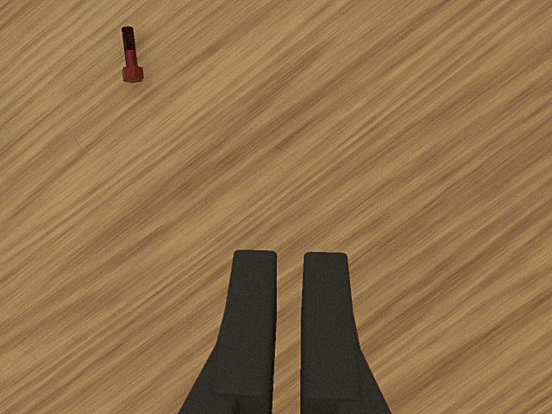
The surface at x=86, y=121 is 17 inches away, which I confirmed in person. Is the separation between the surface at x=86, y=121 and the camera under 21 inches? Yes.
